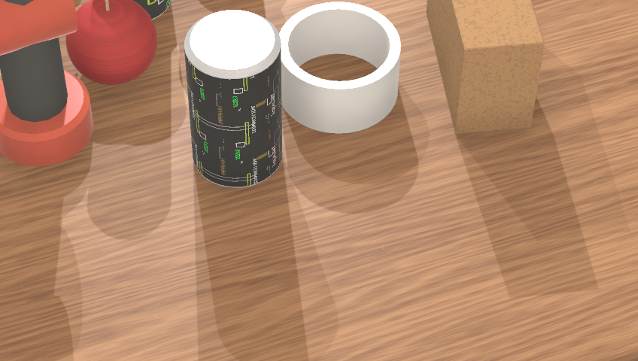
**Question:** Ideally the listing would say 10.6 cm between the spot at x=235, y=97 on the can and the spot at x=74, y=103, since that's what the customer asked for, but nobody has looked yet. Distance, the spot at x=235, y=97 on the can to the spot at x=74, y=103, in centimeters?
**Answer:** About 14.7 cm apart.

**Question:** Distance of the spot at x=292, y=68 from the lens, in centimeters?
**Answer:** About 117.1 cm from the camera.

